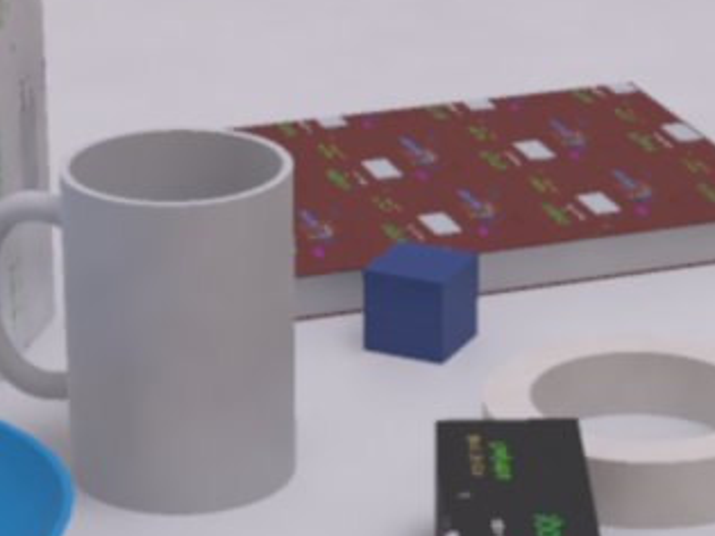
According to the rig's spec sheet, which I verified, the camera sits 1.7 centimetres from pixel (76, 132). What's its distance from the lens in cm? That 1.7 centimetres doesn't fit this picture. I'd estimate 143 centimetres.
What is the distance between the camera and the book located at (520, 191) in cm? 130.6 centimetres.
